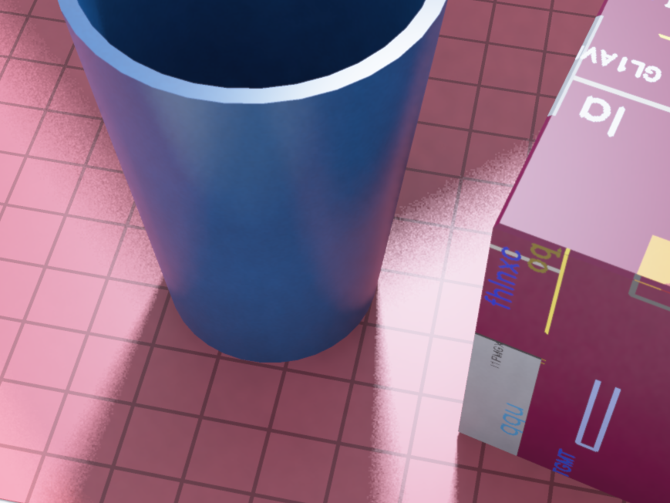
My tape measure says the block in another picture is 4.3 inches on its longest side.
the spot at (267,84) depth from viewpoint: 11.4 inches
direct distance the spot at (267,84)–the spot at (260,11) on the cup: 0.8 inches
